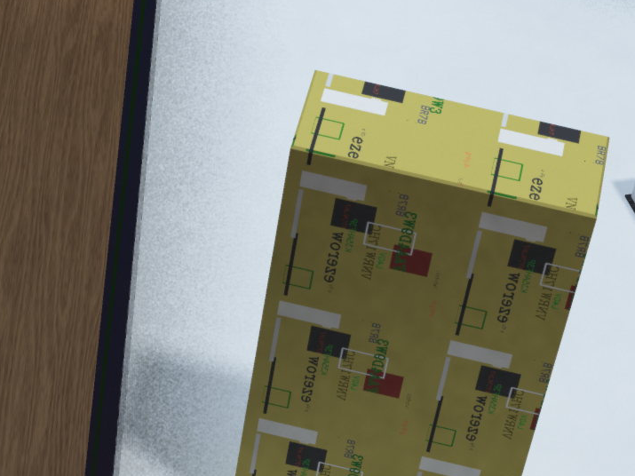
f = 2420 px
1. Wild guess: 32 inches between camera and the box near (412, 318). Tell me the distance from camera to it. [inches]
30.4 inches
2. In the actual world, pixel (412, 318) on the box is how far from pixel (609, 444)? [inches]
6.3 inches
